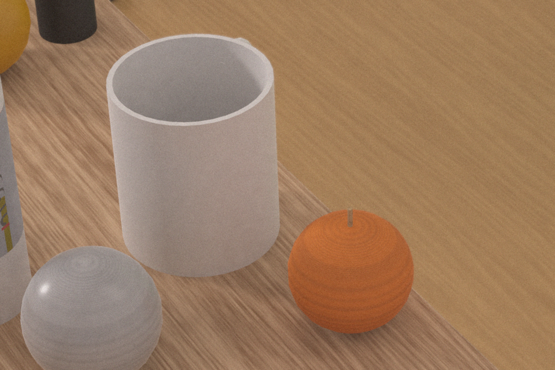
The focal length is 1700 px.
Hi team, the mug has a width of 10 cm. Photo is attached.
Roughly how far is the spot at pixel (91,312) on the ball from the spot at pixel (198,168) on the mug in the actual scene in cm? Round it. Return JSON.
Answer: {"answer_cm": 13}
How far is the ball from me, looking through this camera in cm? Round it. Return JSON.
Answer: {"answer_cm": 94}
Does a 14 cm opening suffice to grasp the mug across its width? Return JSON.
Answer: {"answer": true}
